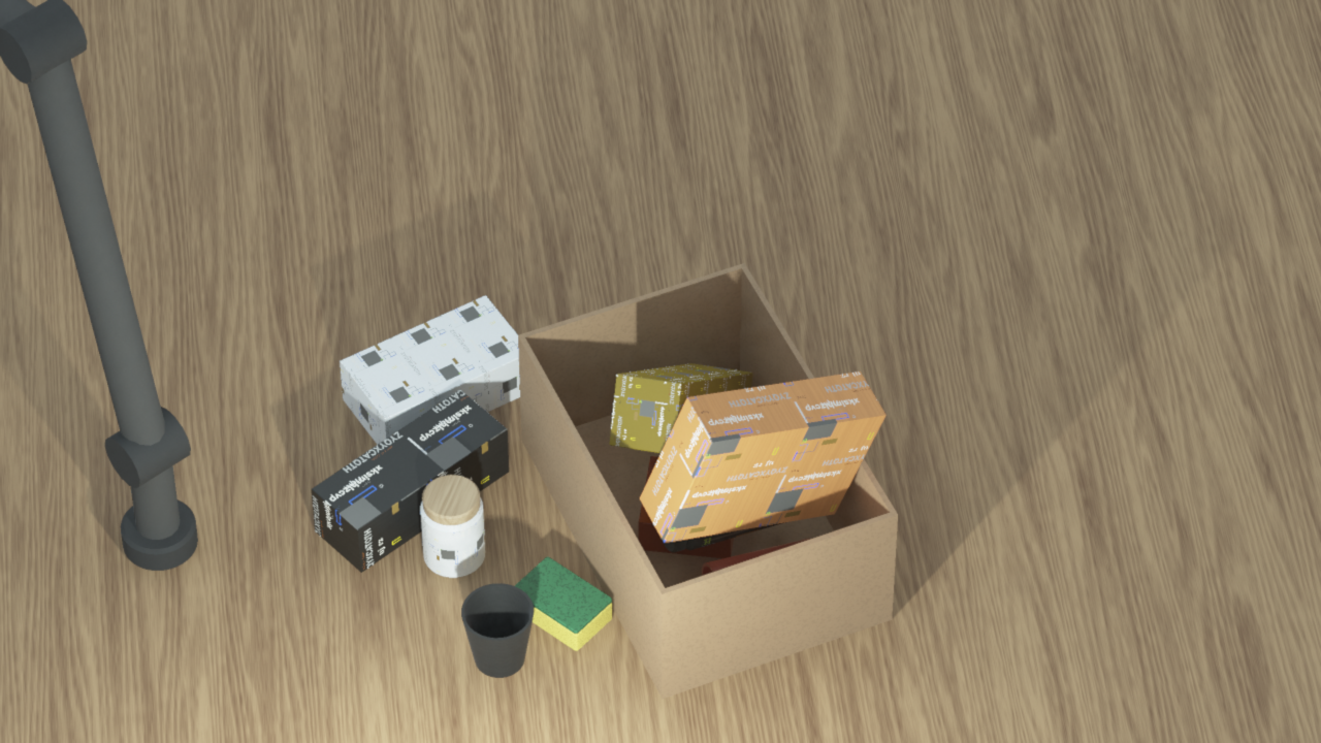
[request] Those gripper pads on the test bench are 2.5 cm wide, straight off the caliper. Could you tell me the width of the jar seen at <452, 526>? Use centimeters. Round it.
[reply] 6 cm
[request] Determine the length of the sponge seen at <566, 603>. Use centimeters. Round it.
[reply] 10 cm
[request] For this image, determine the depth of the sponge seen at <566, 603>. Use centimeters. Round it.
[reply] 465 cm
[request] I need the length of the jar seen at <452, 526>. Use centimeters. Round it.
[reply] 11 cm
